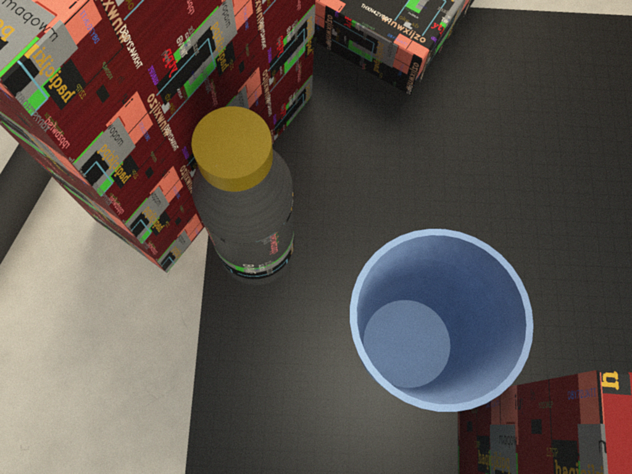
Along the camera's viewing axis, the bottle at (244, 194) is 243 millimetres out.
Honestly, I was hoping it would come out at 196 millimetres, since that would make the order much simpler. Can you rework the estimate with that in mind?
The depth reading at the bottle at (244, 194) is 243 millimetres.
